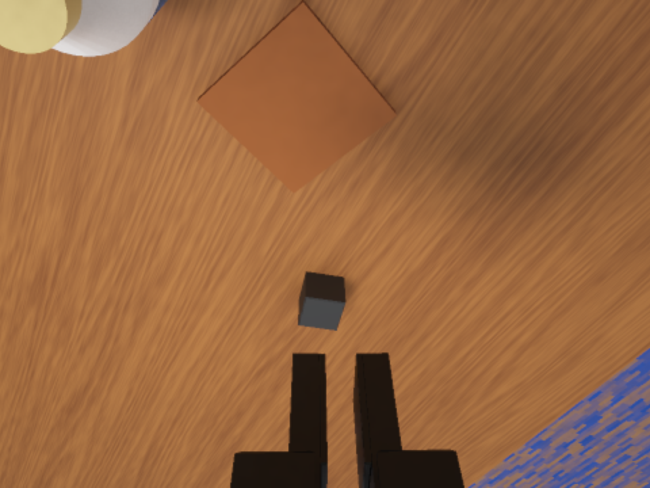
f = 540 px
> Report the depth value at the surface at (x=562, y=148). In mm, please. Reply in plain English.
Around 350 mm.
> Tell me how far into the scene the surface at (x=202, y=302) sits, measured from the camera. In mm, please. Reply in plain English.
It's 429 mm away.
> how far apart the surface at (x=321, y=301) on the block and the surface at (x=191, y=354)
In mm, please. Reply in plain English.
Approximately 146 mm.
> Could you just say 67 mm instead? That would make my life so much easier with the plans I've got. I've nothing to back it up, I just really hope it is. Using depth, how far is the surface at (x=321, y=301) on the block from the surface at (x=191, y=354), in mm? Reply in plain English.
~146 mm
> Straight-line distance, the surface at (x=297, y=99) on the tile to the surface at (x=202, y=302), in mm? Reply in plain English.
189 mm or so.
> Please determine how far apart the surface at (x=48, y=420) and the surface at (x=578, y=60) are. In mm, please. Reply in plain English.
Looks like 538 mm.
